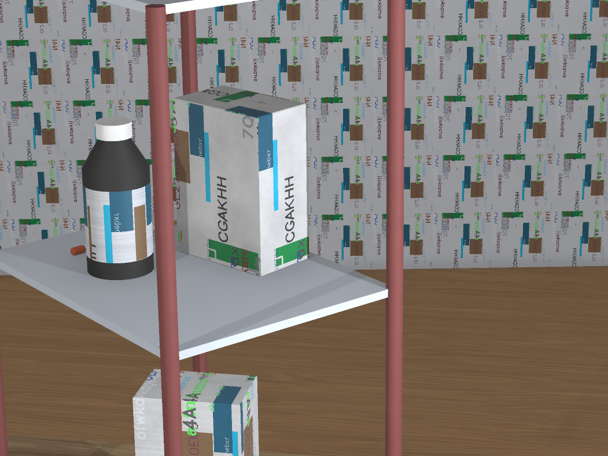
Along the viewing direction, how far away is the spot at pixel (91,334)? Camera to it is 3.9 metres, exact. 3.9 metres
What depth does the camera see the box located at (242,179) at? 1.36 metres
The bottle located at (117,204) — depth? 1.35 metres
